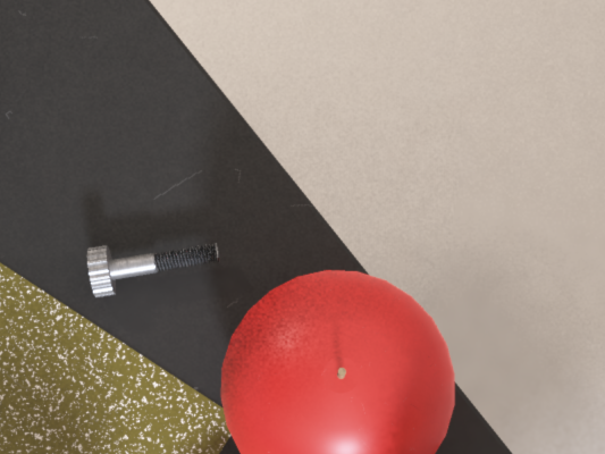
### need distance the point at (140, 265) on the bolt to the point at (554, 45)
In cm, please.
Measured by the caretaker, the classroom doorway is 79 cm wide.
103 cm.

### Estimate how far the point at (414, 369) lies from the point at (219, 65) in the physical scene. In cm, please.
103.5 cm.

